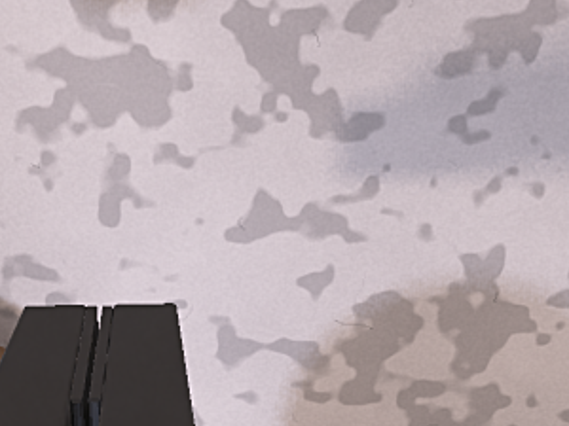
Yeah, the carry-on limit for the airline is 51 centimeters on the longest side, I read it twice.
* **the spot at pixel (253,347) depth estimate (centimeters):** 19
